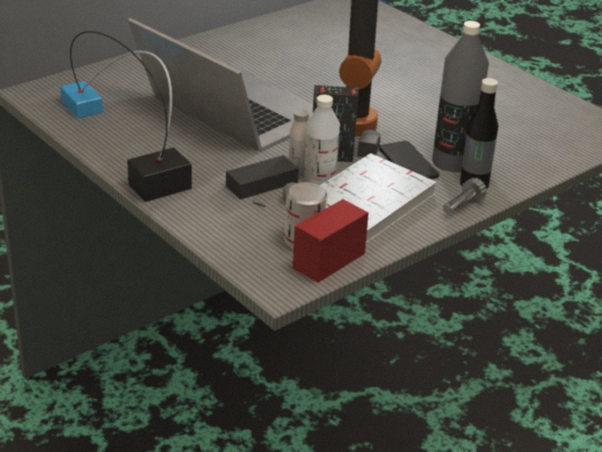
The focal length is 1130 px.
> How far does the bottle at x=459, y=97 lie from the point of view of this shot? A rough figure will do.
Approximately 7 feet.
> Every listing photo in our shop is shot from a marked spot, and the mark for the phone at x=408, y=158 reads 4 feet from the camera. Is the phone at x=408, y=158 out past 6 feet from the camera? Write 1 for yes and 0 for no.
0
